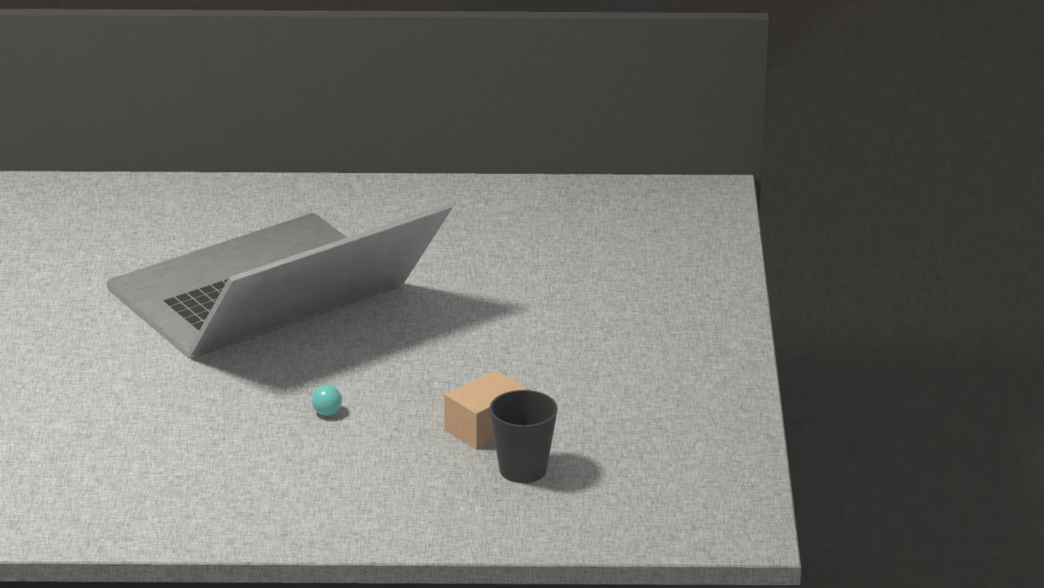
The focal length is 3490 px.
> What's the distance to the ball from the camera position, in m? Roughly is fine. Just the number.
4.5
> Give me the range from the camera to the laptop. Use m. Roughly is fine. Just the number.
4.5
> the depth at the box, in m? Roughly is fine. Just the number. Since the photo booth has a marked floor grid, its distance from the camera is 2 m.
2
